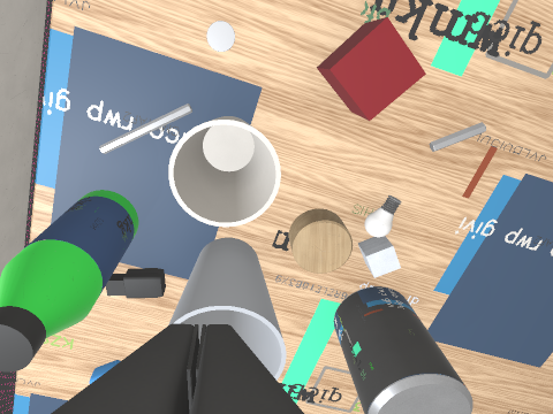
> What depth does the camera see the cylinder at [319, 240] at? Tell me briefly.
Looks like 29.8cm.
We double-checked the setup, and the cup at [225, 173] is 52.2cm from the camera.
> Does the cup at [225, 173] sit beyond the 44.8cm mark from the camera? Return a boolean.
true
